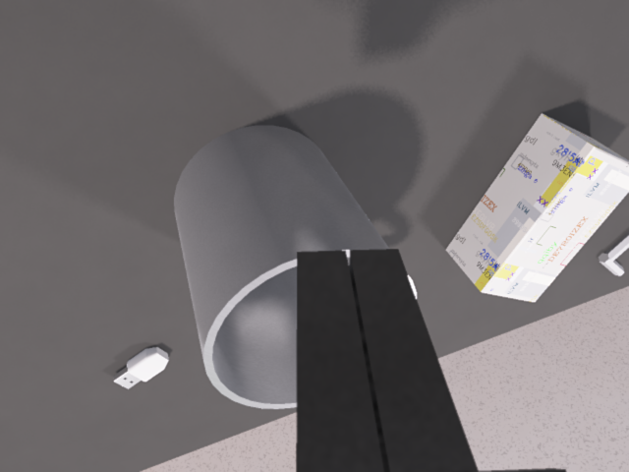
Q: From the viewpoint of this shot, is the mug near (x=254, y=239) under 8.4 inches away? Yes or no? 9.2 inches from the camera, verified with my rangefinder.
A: no
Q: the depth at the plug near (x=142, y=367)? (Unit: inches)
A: 15.5
